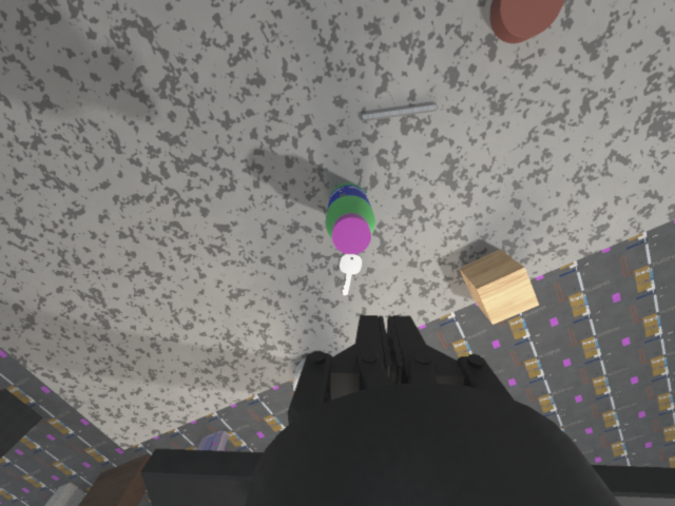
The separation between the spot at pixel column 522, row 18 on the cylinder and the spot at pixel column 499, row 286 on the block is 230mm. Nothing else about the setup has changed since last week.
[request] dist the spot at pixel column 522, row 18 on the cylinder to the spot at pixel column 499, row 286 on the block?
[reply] 230mm
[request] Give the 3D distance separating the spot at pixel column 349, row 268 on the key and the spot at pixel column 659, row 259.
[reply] Approximately 1470mm
